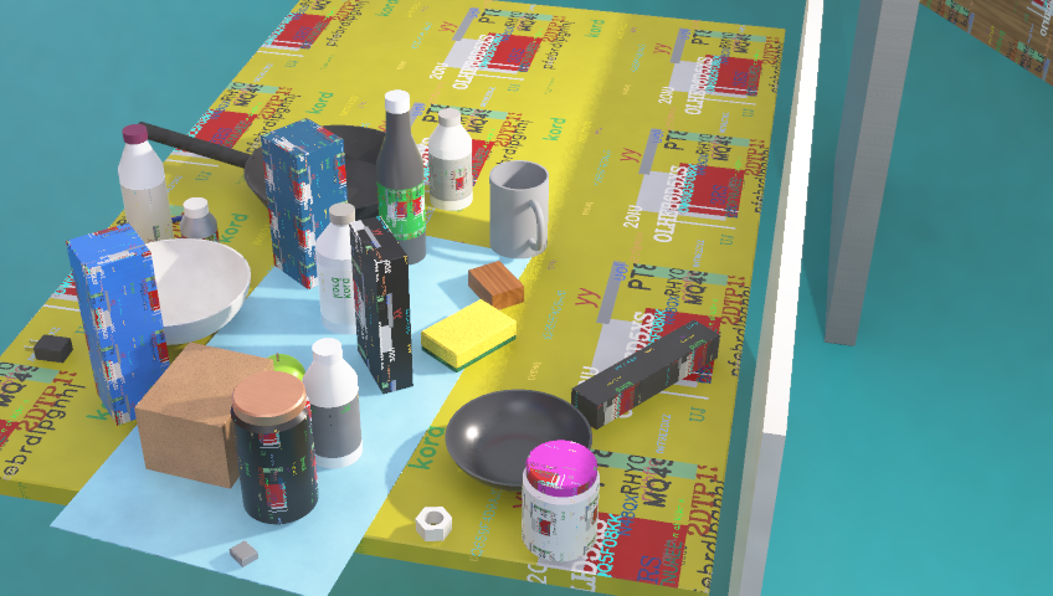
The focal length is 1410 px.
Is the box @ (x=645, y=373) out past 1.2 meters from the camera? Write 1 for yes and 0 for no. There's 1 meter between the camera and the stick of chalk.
1
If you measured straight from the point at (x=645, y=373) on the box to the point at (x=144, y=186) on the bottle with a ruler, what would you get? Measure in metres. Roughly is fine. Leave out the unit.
0.7
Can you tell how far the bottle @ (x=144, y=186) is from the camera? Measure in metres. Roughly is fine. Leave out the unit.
1.8
